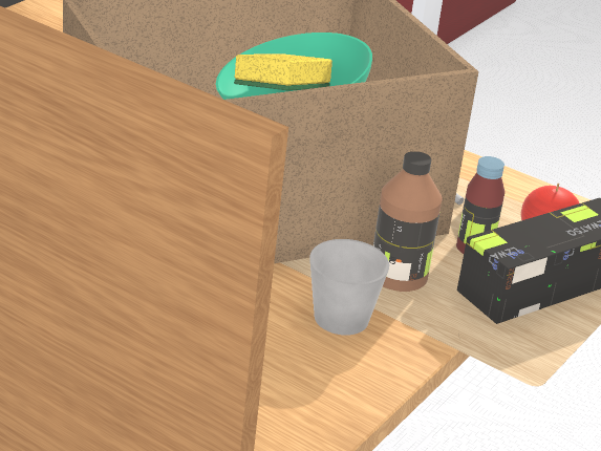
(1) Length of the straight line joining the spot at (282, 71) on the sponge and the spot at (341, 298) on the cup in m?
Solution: Roughly 0.3 metres.
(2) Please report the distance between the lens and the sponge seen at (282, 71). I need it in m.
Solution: Roughly 1.58 metres.
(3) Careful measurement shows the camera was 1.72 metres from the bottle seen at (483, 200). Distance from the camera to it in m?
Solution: 1.72 metres.
